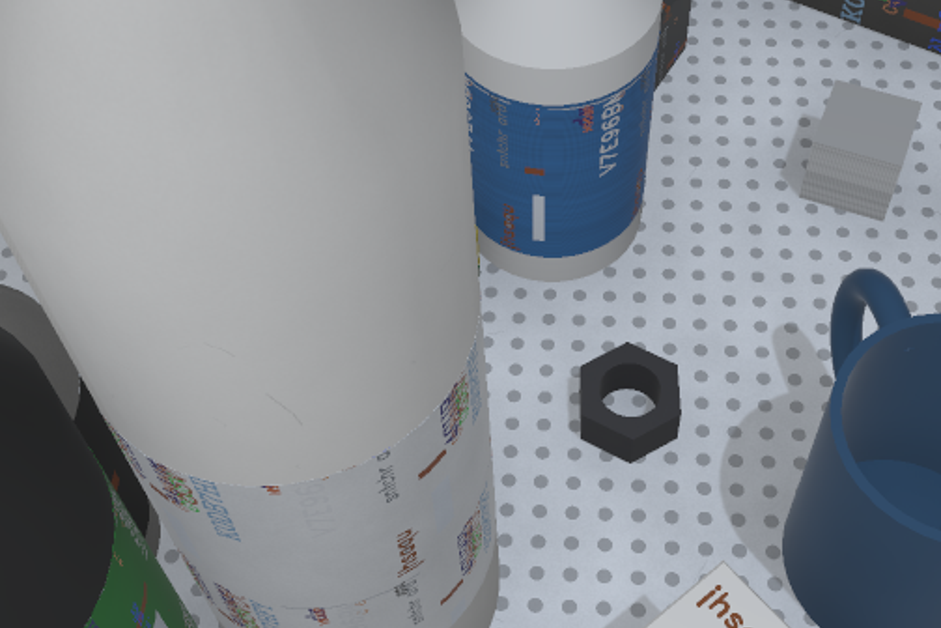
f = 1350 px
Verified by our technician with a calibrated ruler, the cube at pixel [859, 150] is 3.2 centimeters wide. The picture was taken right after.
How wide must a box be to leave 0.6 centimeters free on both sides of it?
Going by the figure you gave, it's 4.4 centimeters.
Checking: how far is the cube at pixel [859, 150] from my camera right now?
49.2 centimeters from the camera.
